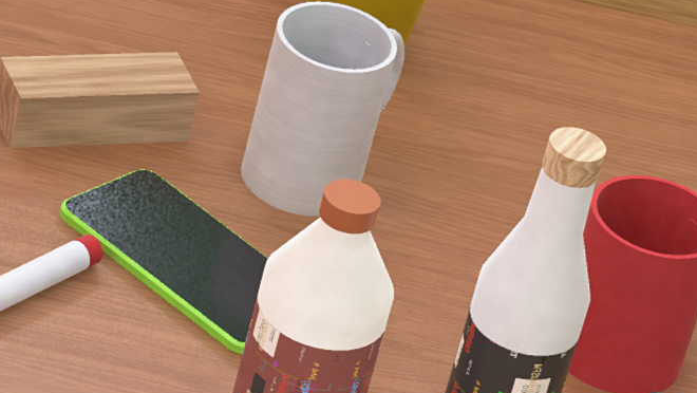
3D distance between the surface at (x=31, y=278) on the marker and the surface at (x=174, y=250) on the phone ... 0.1 m
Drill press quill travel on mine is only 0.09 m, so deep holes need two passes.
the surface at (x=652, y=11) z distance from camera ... 3.29 m
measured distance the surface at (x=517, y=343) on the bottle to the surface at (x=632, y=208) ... 0.23 m
